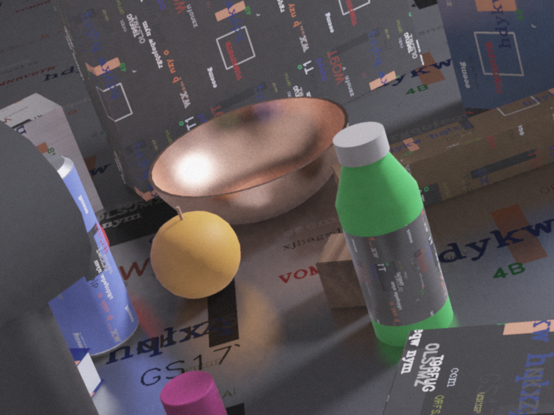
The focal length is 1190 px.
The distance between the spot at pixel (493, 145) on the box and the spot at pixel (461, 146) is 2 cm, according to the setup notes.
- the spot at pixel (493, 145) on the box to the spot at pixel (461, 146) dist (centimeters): 2
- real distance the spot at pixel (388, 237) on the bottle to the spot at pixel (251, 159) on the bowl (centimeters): 28.2
